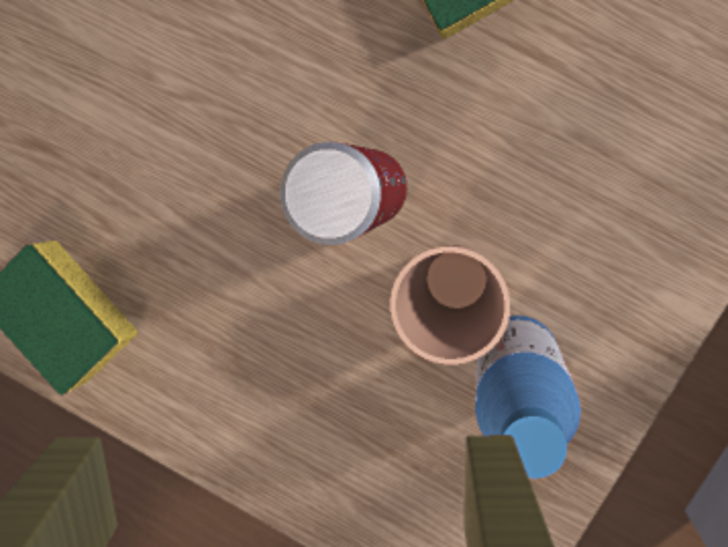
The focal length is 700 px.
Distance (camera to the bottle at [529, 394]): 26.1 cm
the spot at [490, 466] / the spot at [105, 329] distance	33.8 cm
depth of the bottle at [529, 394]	26.1 cm
